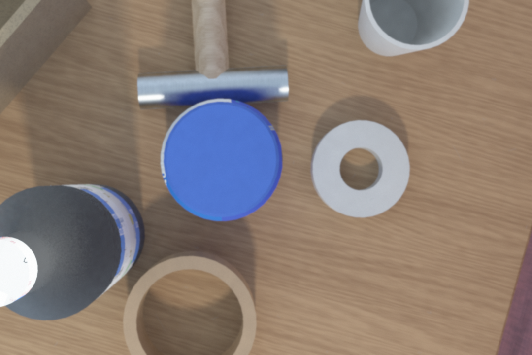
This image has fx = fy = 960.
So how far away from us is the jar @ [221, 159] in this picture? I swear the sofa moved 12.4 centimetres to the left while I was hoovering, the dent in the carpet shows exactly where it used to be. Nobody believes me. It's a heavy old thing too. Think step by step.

Real span ≈ 8.0 cm
Endpoints: (160, 159), (282, 159)
Span in pixels = 282 - 160 = 122 px
Depth = focal length × real span / span in pixels = 960 × 8.0 / 122 = 63.0 cm
